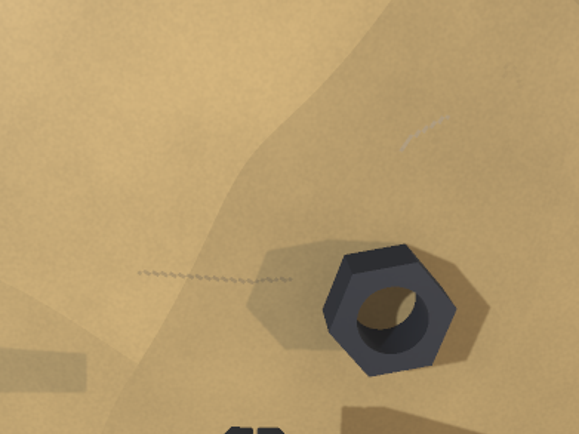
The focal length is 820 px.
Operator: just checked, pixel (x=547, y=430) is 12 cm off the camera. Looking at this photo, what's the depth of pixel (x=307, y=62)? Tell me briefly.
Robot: Pixel (x=307, y=62) is at a depth of 10.2 cm.
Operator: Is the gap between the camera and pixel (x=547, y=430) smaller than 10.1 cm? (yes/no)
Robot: no
